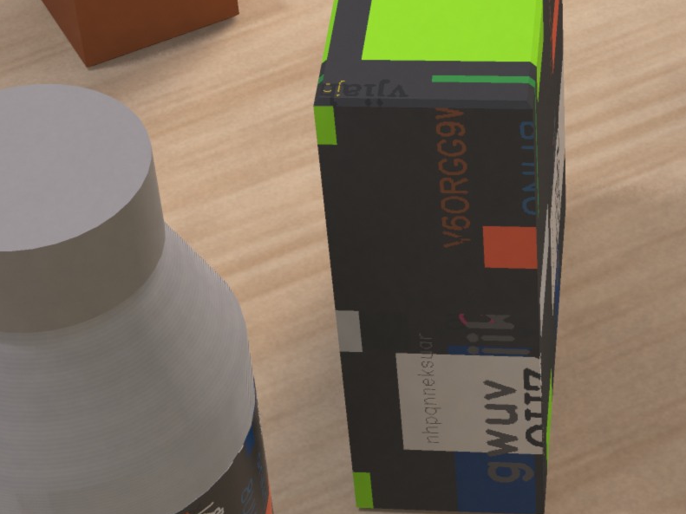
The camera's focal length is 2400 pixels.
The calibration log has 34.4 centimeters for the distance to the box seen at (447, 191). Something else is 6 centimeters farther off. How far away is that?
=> That comes to 40.4 centimeters.
